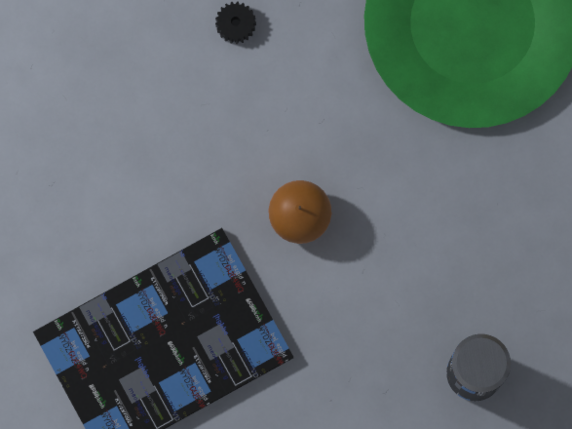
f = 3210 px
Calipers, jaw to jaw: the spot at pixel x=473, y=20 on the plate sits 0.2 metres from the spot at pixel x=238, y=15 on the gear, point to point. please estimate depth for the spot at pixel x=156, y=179 2.7 metres
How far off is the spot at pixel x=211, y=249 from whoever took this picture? 2.7 metres
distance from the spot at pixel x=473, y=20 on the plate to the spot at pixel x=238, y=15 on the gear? 0.2 metres
